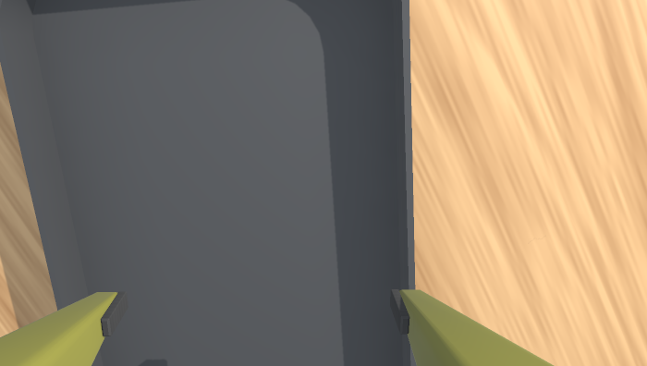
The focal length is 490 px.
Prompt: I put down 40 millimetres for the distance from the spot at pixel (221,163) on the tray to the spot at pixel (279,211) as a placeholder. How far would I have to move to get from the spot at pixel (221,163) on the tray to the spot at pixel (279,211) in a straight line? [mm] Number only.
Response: 33

